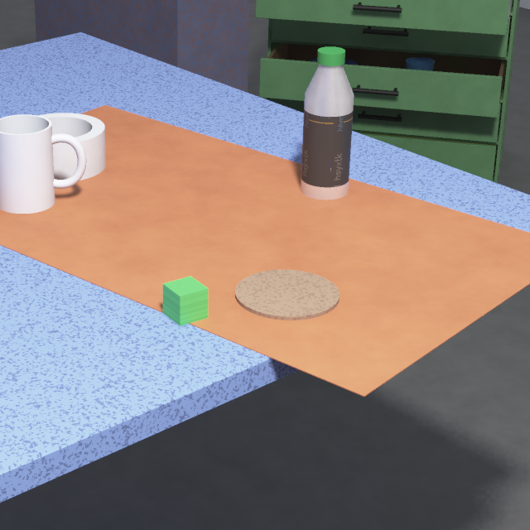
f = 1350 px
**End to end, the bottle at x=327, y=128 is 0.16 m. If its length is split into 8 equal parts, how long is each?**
0.02 m.

